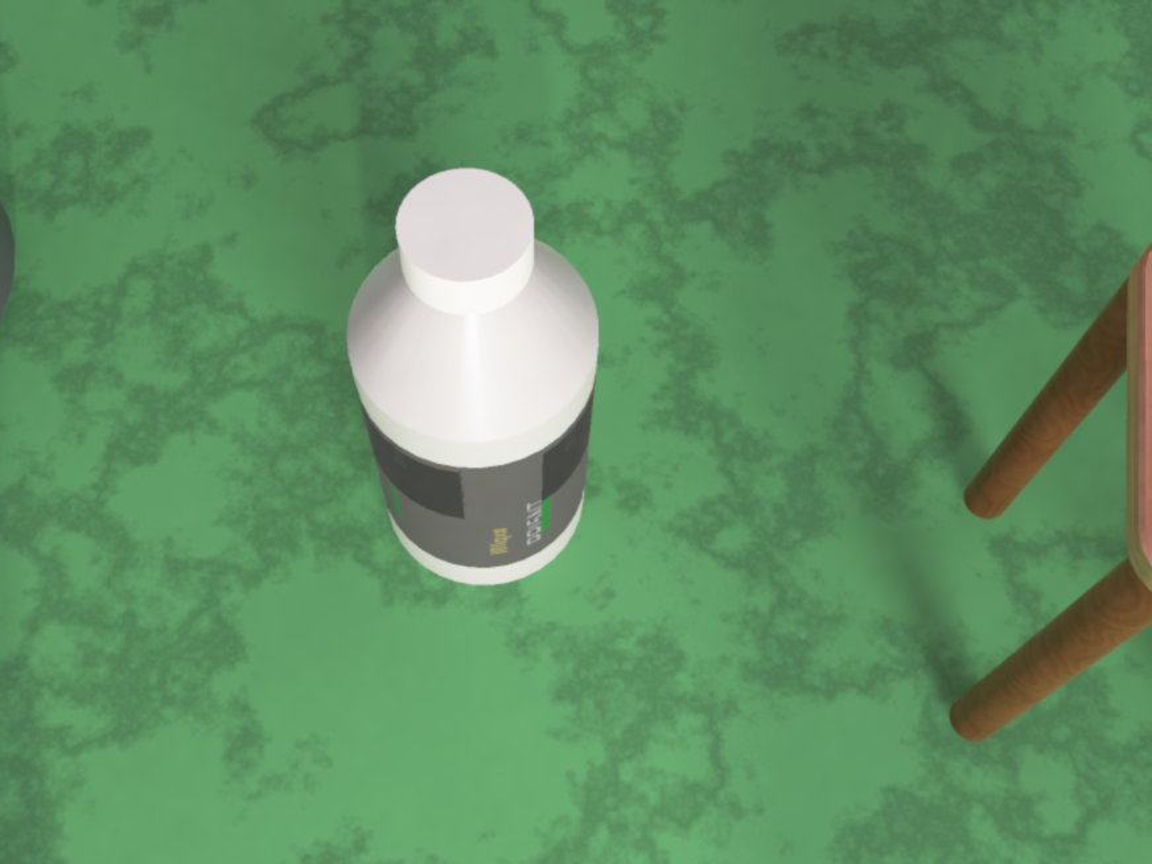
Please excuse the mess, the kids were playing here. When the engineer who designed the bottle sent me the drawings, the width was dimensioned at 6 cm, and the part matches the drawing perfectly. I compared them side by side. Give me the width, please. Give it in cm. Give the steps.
Real size: about 6.0 cm (your figure)
No estimate is needed, so the answer is 6.0 cm.
